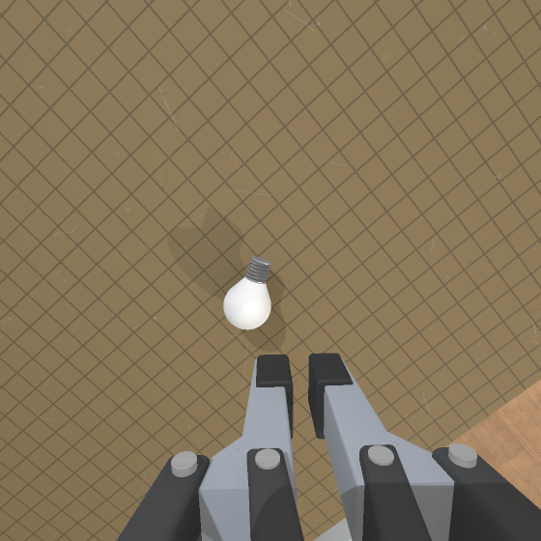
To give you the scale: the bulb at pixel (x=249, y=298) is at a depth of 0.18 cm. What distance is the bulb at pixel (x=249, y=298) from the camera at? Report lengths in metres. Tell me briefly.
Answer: That 0.18 cm doesn't fit this picture. I'd estimate 0.18 m.
